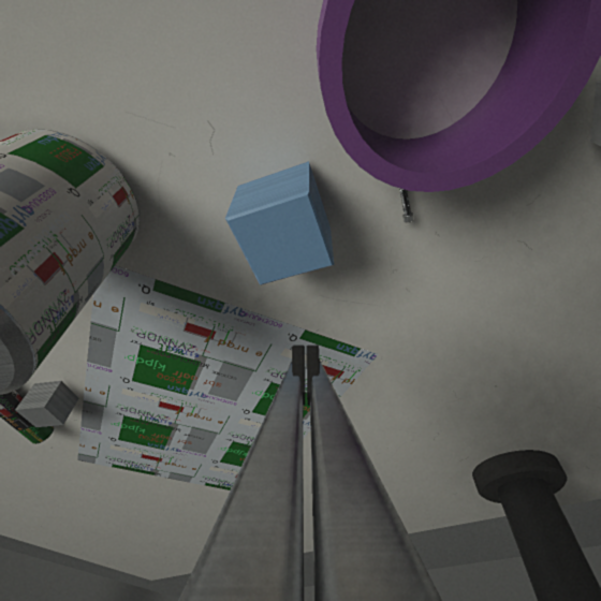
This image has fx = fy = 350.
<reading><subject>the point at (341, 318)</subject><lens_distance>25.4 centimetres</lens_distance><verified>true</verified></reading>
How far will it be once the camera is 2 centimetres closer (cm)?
23.4 centimetres
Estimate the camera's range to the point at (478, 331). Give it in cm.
Roughly 26 centimetres
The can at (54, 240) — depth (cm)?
Roughly 13.5 centimetres
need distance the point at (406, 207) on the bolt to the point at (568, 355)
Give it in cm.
Roughly 19.6 centimetres
